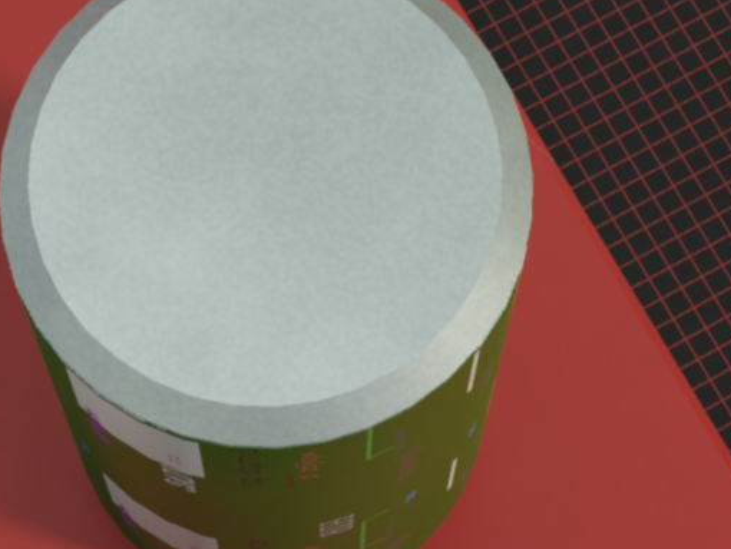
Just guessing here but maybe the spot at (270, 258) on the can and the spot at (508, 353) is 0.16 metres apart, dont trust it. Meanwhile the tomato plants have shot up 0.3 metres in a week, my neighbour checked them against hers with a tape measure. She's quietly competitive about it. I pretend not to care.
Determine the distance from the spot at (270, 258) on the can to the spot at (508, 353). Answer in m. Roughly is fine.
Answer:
0.13
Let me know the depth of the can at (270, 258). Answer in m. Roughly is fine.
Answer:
0.35
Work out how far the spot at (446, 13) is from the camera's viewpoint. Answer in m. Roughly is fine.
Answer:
0.36
